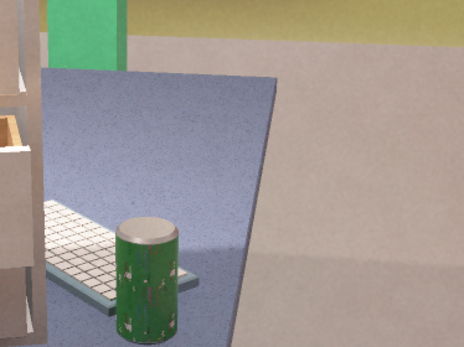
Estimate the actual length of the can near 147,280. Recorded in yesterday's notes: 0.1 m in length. The overall length of the can near 147,280 works out to 0.1 m.
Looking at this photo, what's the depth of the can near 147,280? Seen from the camera, the can near 147,280 lies at a depth of 0.95 m.
